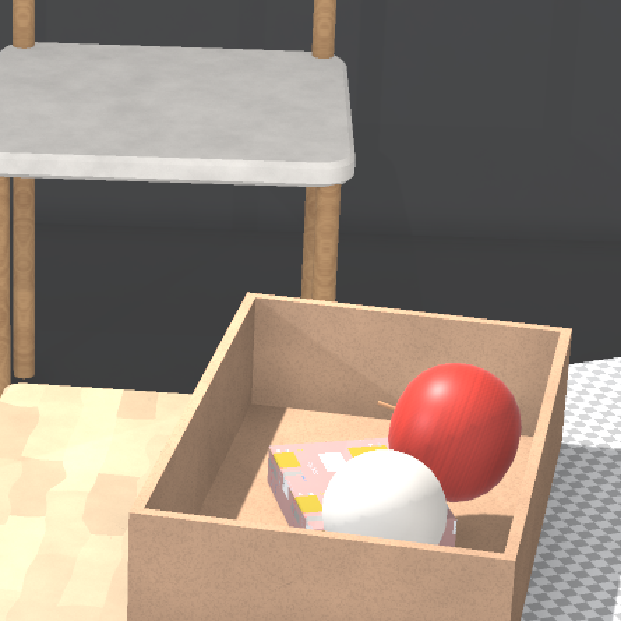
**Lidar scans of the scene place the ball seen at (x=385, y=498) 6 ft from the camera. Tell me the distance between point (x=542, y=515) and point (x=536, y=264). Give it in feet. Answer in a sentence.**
Between point (x=542, y=515) and point (x=536, y=264), the distance is 11 ft.

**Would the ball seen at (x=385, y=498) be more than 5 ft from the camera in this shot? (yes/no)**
yes

